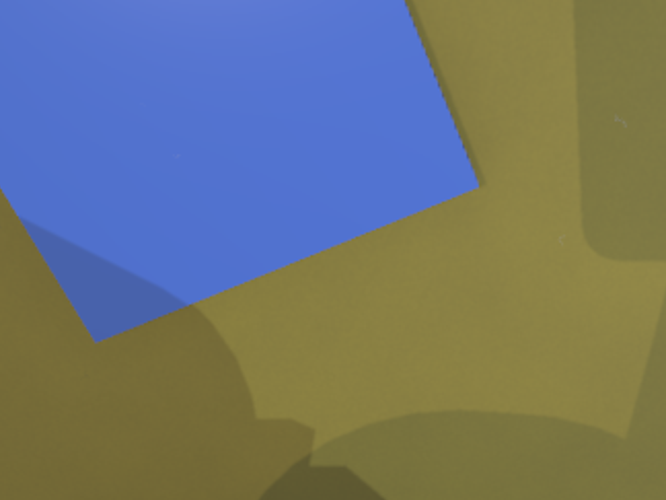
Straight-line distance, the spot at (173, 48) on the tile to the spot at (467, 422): 8 cm.
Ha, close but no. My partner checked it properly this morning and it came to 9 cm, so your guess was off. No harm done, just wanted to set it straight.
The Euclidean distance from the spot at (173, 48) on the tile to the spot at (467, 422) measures 9 cm.
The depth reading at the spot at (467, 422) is 18 cm.
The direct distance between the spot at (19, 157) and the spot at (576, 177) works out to 10 cm.
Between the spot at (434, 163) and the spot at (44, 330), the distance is 8 cm.
